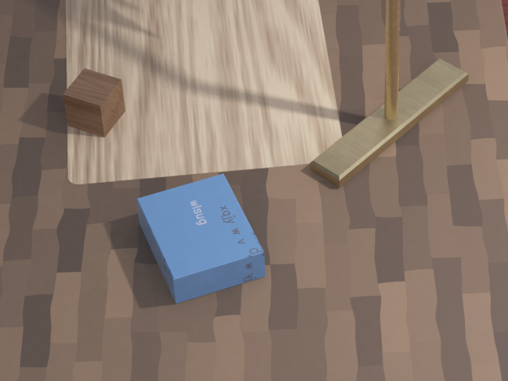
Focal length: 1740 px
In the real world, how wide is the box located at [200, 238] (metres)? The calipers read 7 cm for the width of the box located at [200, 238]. 0.07 m
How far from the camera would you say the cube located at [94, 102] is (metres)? approx. 1.3 m
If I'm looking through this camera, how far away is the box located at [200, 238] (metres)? approx. 1.2 m
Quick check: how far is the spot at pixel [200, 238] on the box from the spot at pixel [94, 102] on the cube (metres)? approx. 0.16 m
